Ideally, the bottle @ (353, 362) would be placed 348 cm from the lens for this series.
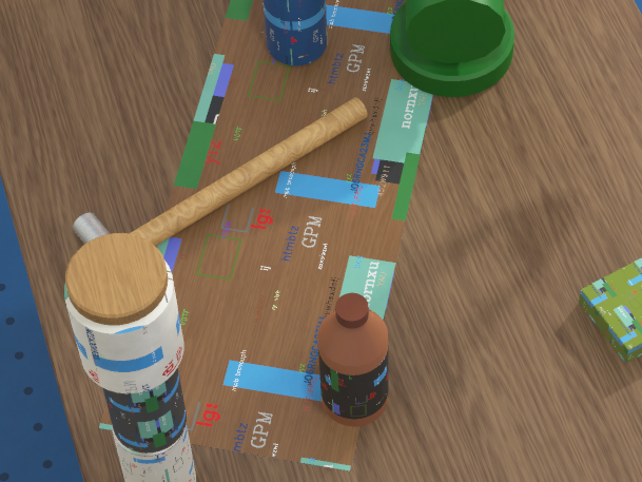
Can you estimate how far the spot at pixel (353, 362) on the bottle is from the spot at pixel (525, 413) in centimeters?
roughly 20 cm
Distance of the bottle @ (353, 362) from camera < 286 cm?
yes
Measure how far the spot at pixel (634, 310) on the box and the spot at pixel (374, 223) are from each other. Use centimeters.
roughly 28 cm
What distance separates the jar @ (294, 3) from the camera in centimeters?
roughly 197 cm
